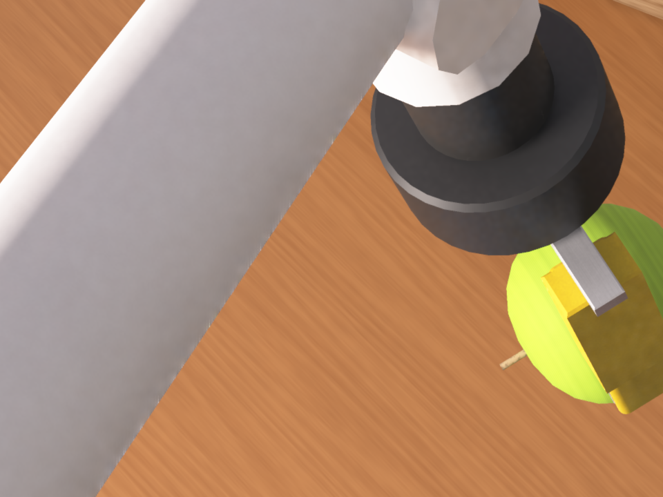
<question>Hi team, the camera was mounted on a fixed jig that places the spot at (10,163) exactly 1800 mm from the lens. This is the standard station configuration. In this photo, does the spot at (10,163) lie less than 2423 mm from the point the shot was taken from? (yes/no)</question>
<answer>Yes</answer>
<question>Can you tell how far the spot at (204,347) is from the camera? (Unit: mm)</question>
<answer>1706 mm</answer>
